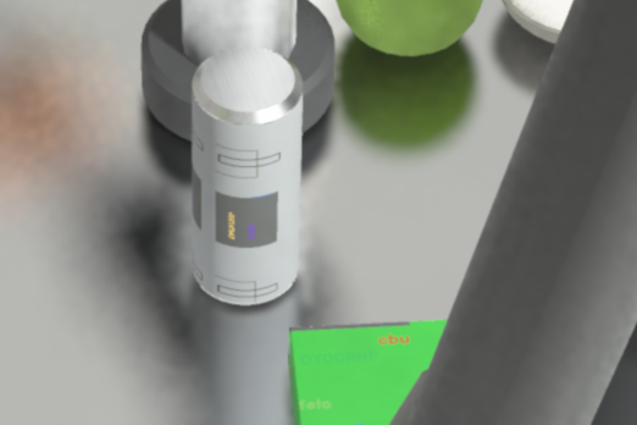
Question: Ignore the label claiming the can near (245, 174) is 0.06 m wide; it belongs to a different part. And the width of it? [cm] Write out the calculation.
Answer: Depth ≈ 195.0 cm
Edge pixels: (192, 175), (299, 175)
Size in pixels = 299 − 192 = 107 px
Focal length ≈ 4020 px
Physical size = depth × size in pixels ÷ focal length = 195.0 × 107 ÷ 4020 = 5.2 cm
